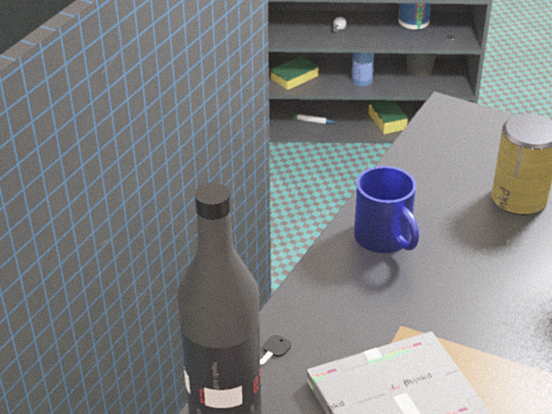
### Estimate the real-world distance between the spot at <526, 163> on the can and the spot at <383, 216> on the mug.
Roughly 0.2 m.

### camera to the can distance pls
Roughly 1.35 m.

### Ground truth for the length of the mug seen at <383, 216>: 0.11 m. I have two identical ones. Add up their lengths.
0.22 m.

